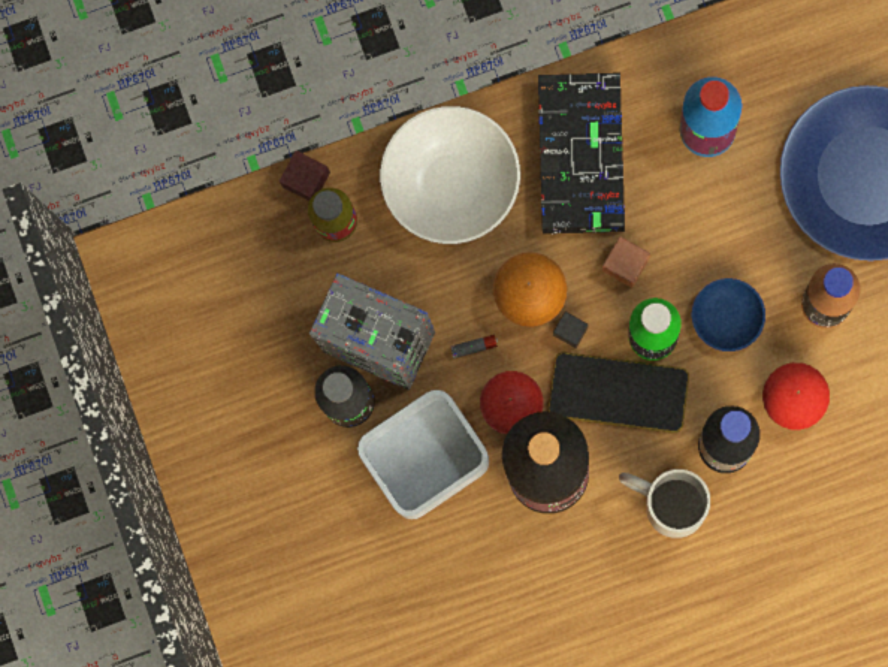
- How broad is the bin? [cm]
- Approximately 12 cm
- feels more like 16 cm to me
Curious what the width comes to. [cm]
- Approximately 12 cm
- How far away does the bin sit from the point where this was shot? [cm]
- Approximately 313 cm
